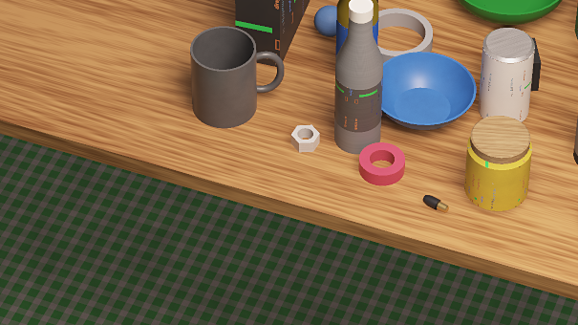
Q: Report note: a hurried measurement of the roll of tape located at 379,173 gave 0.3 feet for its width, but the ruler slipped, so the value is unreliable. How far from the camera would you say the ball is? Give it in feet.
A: roughly 10.3 feet
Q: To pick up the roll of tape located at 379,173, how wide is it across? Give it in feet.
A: roughly 0.2 feet
